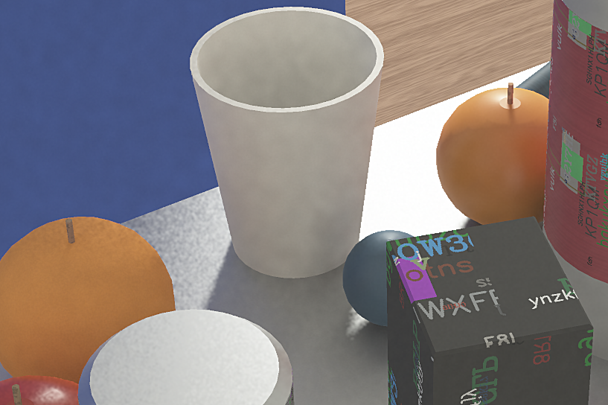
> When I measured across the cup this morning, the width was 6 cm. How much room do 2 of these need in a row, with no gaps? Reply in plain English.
It works out to 12 cm.
